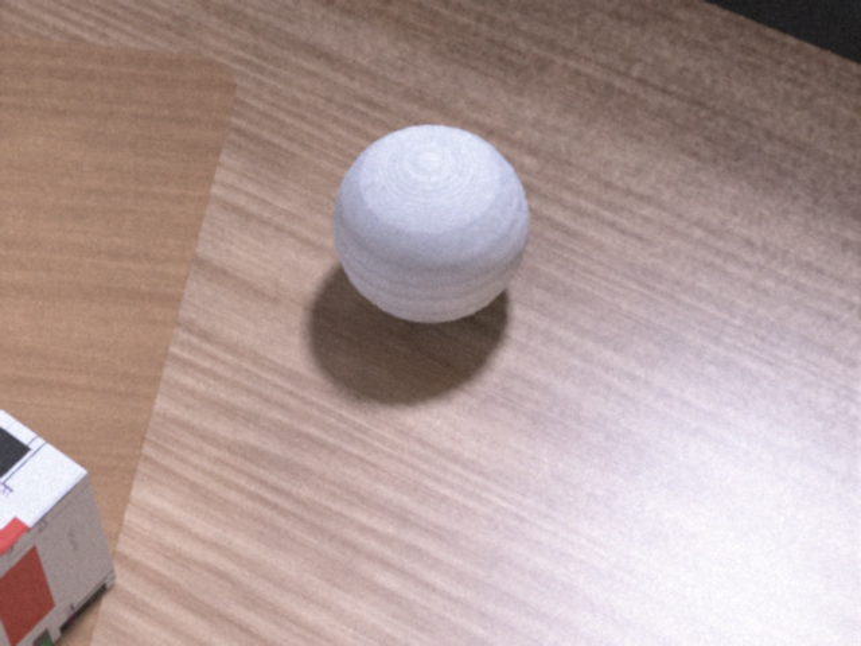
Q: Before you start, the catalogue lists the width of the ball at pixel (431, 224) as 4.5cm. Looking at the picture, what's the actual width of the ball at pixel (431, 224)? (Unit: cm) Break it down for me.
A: Actual size ≈ 4.5 cm, as given
So the width is 4.5 cm.
